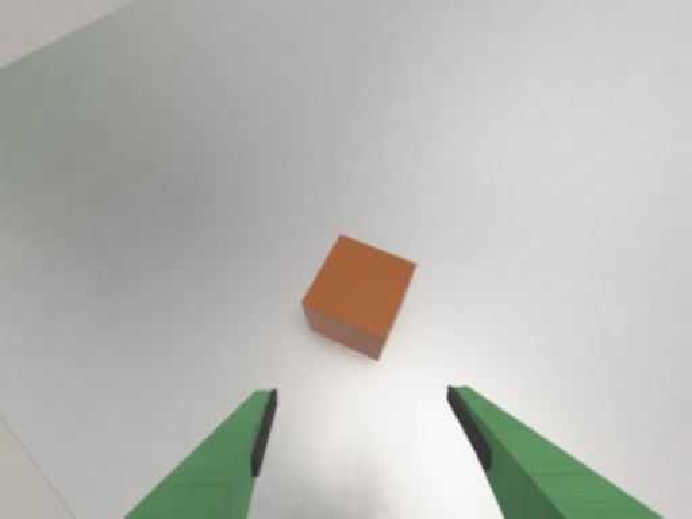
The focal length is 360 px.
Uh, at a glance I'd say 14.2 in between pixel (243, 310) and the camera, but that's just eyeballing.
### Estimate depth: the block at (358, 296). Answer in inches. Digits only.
8.5

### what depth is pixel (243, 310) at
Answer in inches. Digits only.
10.7

